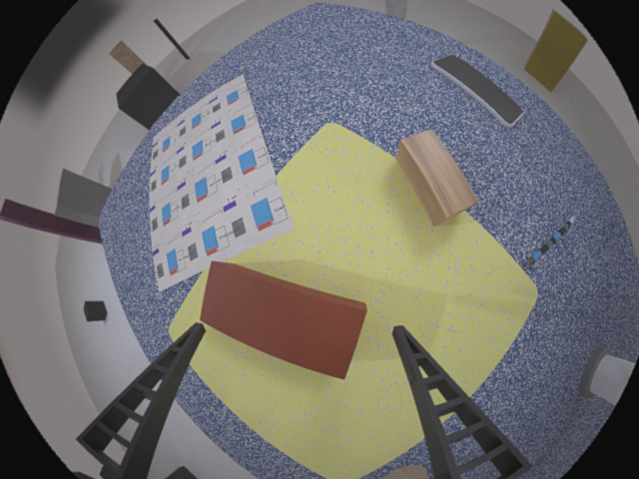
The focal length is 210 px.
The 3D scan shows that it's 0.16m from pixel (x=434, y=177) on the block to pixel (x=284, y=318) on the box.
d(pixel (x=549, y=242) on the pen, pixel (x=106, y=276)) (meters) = 2.56
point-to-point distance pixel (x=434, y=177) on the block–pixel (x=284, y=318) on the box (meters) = 0.16
